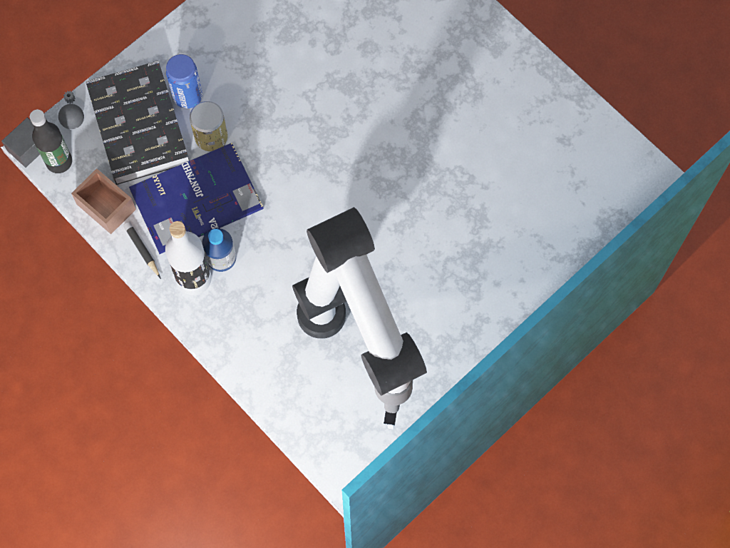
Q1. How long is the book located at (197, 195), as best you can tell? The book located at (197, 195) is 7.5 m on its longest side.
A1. Roughly 0.25 m. The 7.5 m figure must have the wrong number or unit.

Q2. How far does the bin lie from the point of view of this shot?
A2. Maybe 3.23 m.

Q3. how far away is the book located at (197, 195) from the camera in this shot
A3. Somewhere near 3.22 m.

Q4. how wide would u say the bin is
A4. 0.12 m wide.

